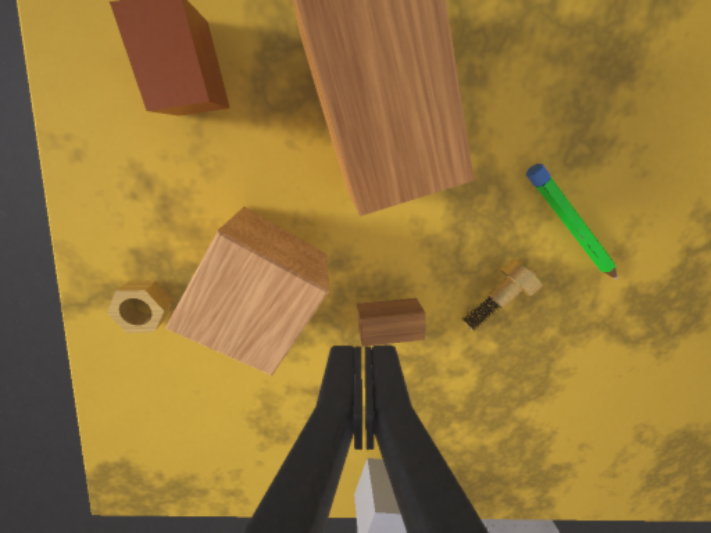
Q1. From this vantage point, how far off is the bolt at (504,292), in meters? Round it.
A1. approx. 0.2 m

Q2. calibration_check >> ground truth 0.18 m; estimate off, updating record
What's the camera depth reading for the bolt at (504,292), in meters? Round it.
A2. 0.18 m

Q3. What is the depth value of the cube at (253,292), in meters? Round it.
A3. approx. 0.13 m

